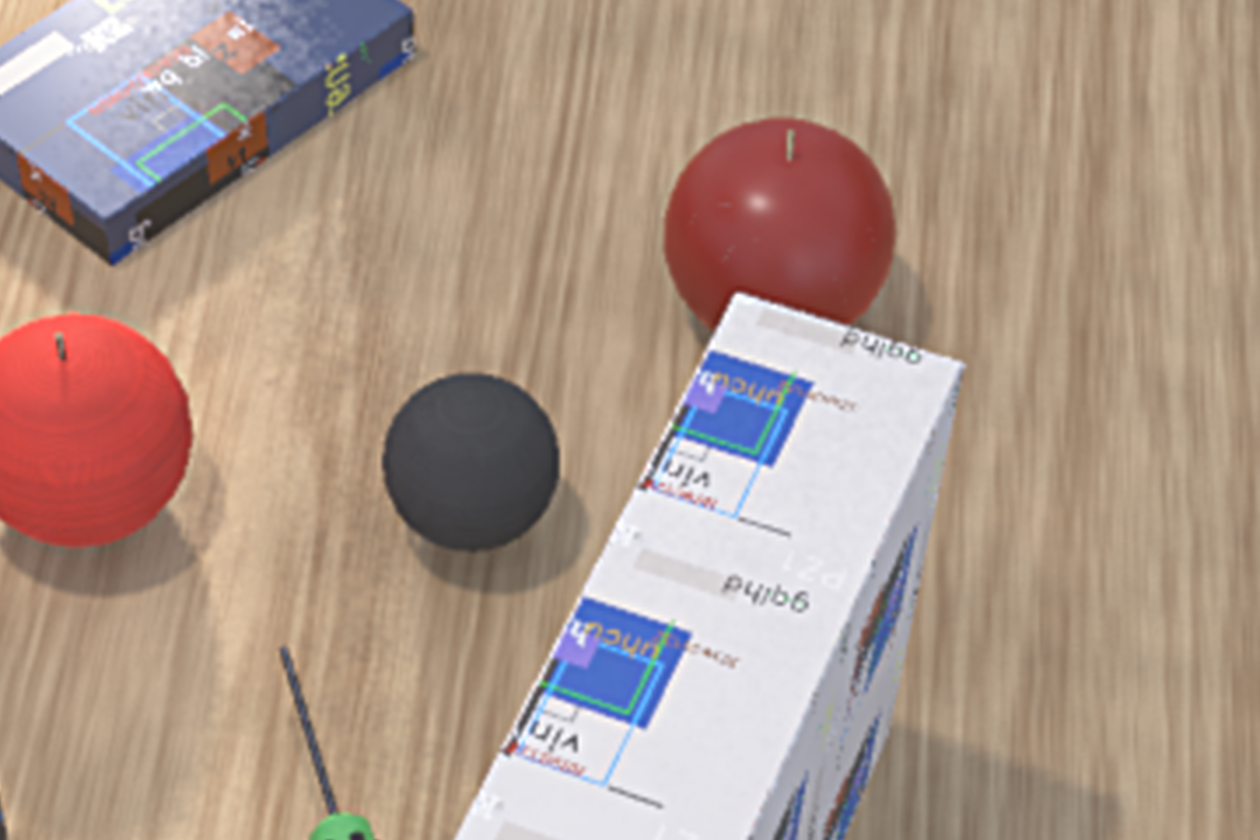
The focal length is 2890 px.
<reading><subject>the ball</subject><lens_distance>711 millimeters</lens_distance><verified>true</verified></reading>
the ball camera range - 711 millimeters
